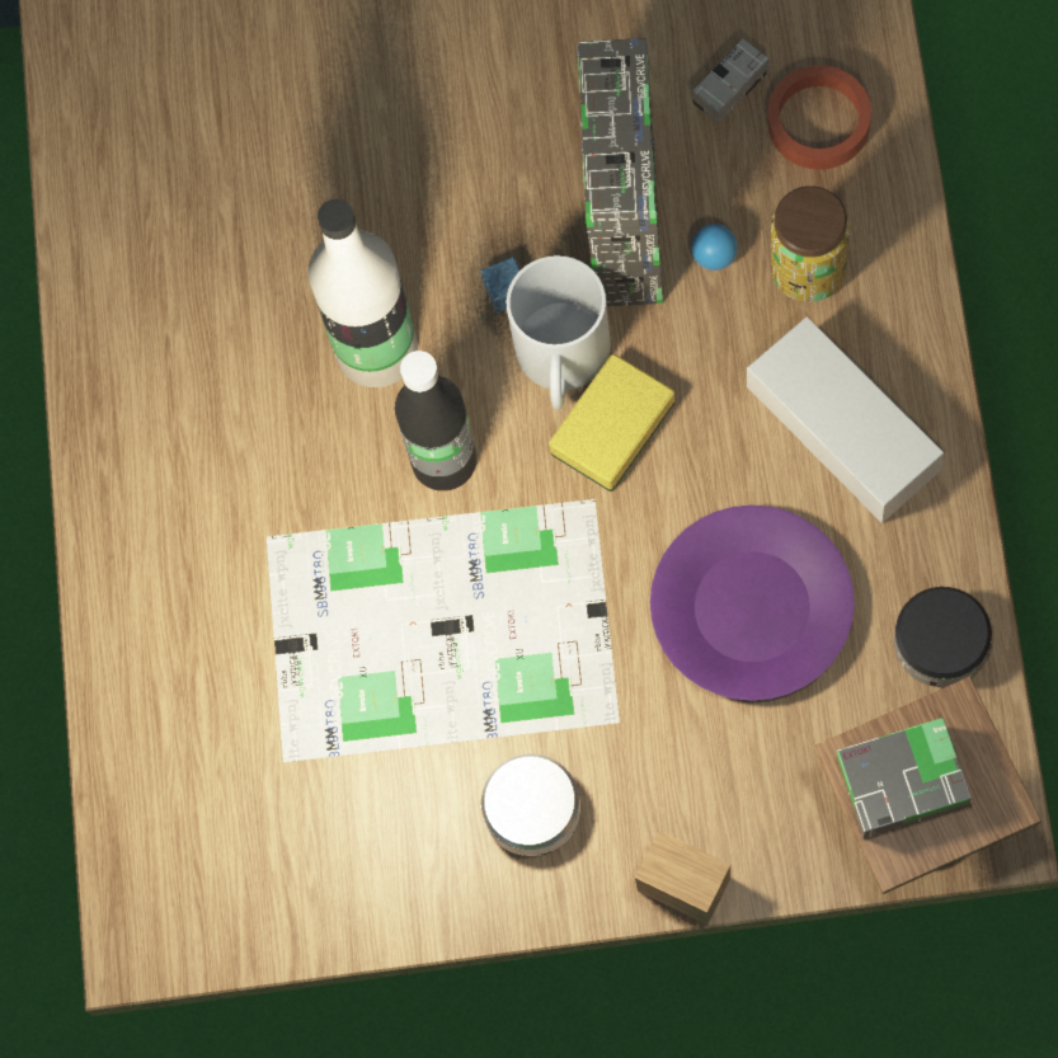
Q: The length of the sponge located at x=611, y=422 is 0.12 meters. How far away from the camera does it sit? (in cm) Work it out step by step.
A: Real span = 12.0 cm, as given
Edge pixels: (578, 470), (646, 374)
Apparent span = √((646 − 578)² + (470 − 374)²) = 118 px
Focal length ≈ 3200 px
Depth = focal length × real span ÷ apparent span = 3200 × 12.0 ÷ 118 = 325.4 cm
